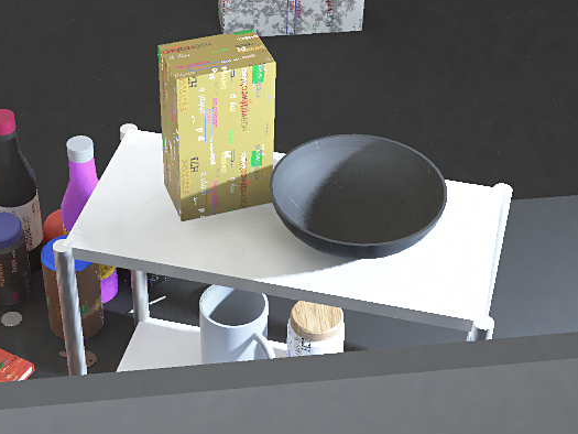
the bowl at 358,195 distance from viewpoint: 46.9 inches.
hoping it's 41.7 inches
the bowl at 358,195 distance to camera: 46.9 inches.
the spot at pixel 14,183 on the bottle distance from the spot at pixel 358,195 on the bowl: 18.6 inches.
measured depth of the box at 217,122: 43.3 inches.
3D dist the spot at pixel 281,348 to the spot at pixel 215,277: 13.3 inches.
